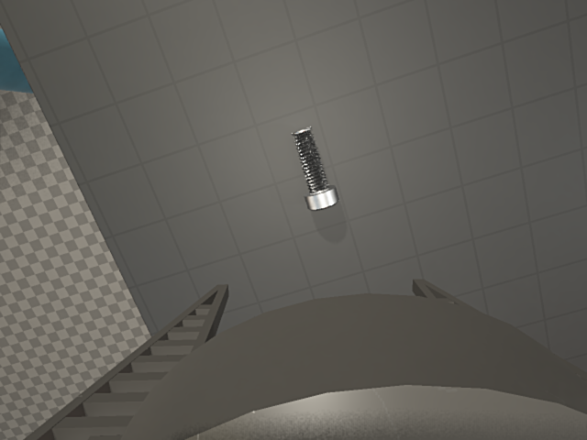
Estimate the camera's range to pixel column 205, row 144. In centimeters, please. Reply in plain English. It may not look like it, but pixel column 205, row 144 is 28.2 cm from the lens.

You said it's 28.2 centimetres.

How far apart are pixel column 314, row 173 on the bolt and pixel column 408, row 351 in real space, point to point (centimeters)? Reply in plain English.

23.5 centimetres

